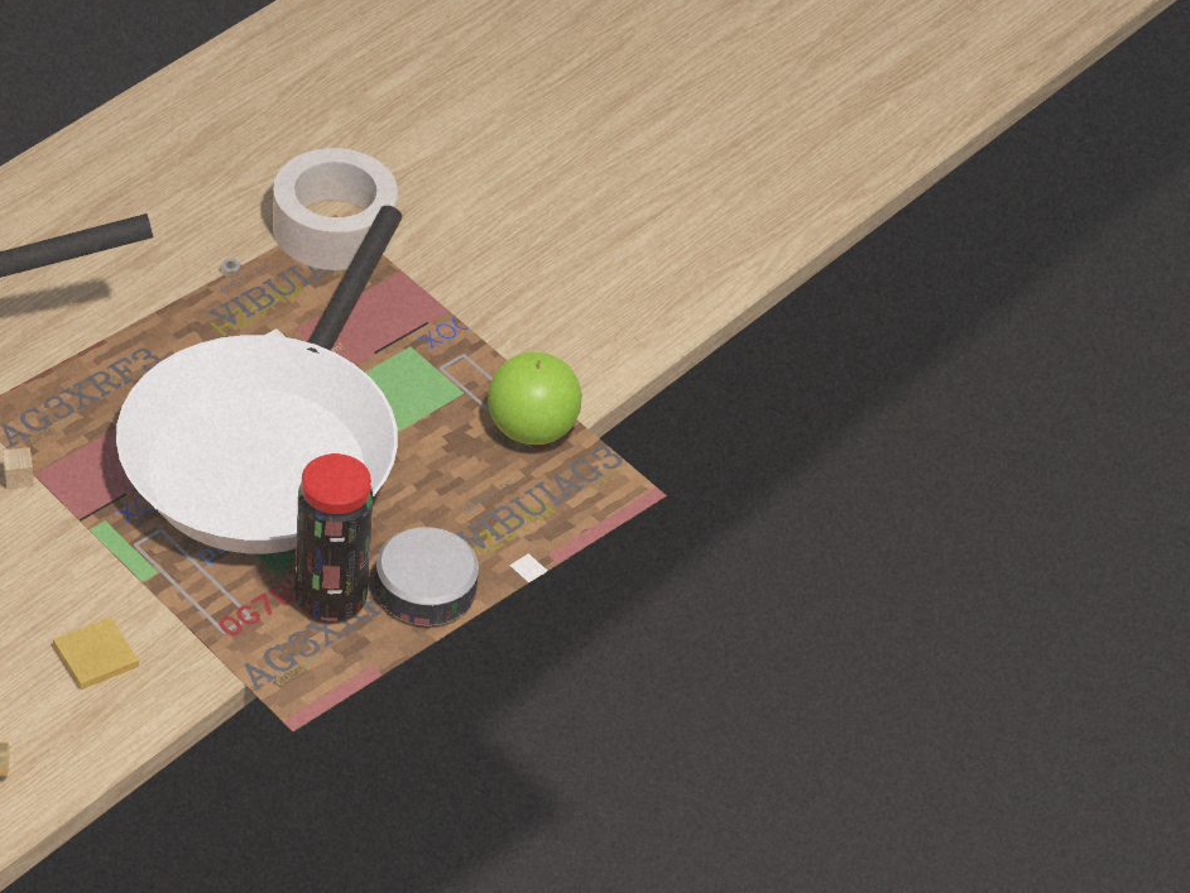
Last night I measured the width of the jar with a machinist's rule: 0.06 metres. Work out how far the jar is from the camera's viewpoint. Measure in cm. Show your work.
Actual span = 6.0 cm (given)
Edge pixels: (297, 535), (369, 538)
Apparent span = √((369 − 297)² + (538 − 535)²) = 72 px
Focal length ≈ 3130 px
Depth = focal length × actual span / apparent span = 3130 × 6.0 / 72 = 260.8 cm
